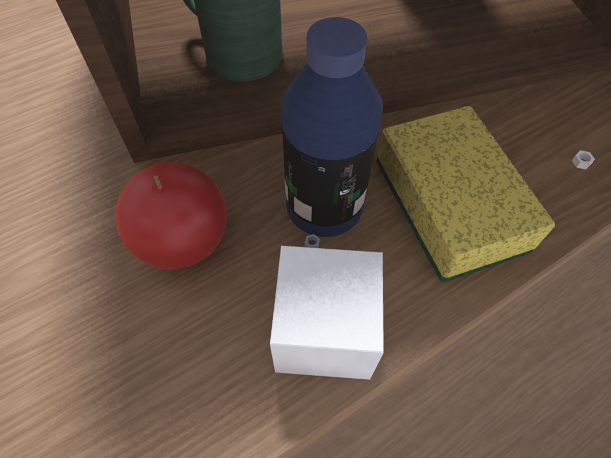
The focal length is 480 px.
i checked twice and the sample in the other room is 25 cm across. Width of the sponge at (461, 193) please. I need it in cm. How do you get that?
Distance ≈ 34.4 cm
Endpoints: (406, 218), (510, 162)
Span in the image = √((510 − 406)² + (218 − 162)²) = 118 px
True span = distance × span in the image ÷ focal length = 34.4 × 118 ÷ 480 = 8.5 cm
